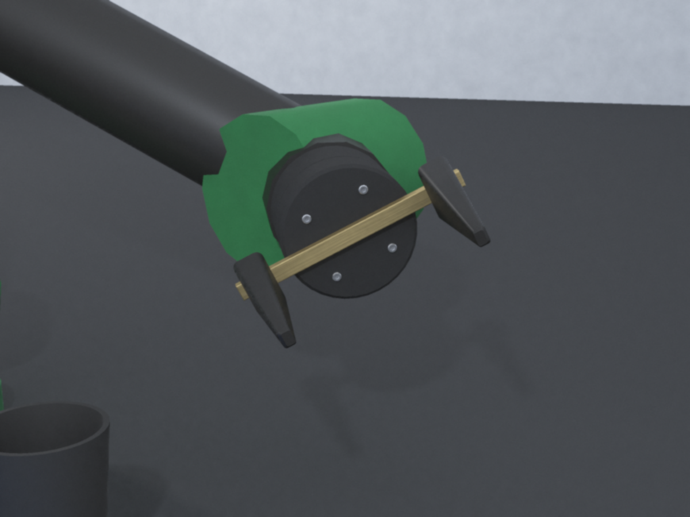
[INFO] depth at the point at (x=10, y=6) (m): 0.689
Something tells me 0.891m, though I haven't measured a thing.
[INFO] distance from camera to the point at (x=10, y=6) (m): 0.689
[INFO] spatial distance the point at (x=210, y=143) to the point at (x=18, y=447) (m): 0.226
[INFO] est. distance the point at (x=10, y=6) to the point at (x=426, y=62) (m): 2.526
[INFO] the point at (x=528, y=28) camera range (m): 2.981
